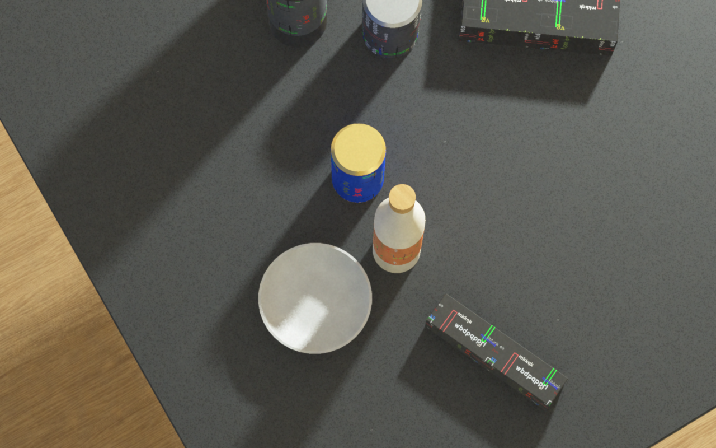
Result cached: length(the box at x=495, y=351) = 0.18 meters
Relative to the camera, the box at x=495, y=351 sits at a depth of 2.06 meters.
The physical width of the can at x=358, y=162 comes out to 0.06 meters.
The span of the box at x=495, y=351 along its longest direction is 0.18 meters.
